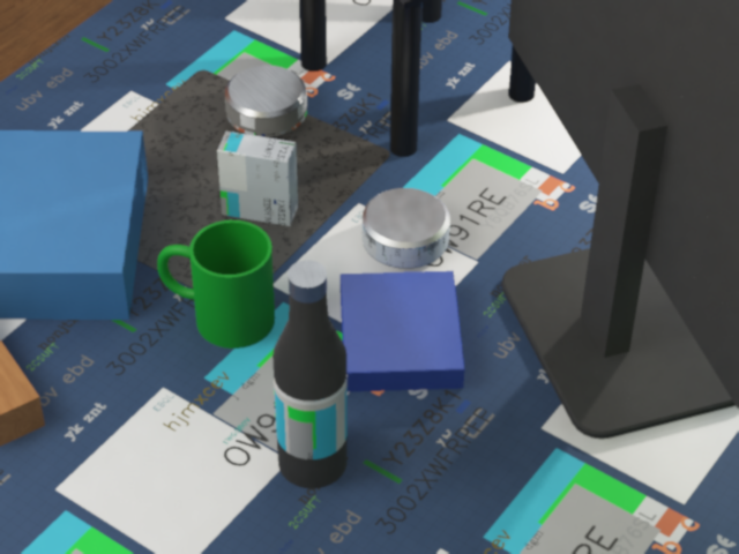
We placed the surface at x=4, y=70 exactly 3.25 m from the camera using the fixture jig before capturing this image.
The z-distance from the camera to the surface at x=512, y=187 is 1.74 m.
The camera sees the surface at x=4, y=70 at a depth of 3.25 m.
